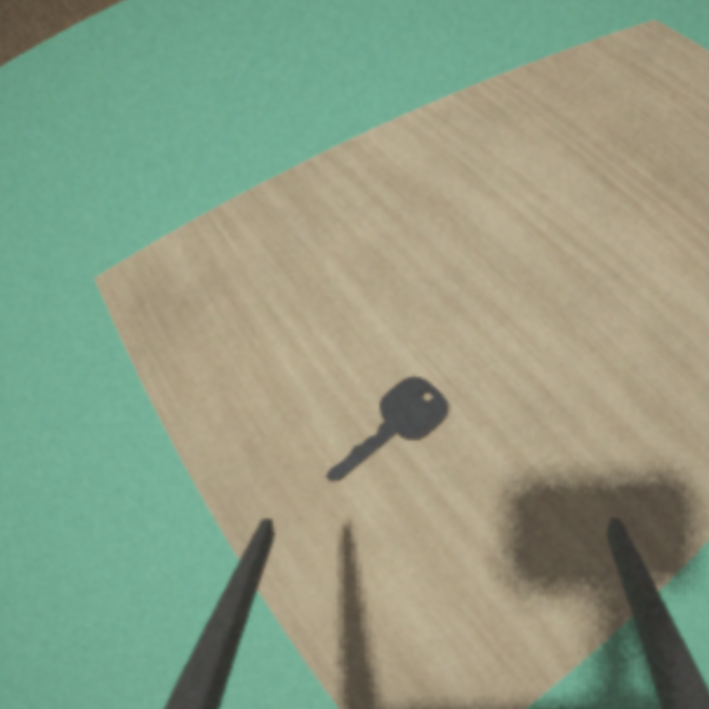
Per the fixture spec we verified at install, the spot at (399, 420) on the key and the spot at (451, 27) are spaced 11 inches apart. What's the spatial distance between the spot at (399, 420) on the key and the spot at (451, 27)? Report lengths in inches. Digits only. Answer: 11
